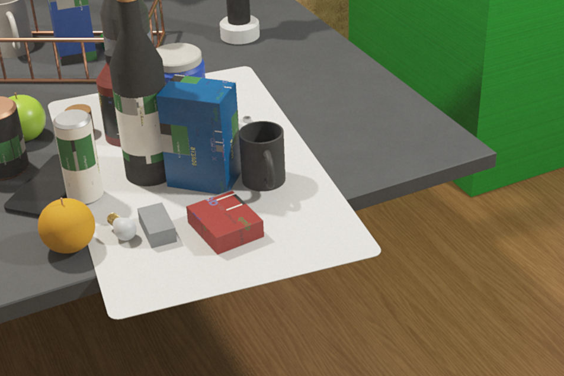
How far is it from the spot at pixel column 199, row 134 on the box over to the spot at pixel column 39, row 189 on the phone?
0.26 m.
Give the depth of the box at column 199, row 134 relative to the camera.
1.34 m.
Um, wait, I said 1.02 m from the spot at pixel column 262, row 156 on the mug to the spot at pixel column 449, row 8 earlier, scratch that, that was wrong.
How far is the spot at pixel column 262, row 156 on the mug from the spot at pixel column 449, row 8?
1.08 m.
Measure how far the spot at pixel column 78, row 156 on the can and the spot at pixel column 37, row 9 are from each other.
0.78 m.
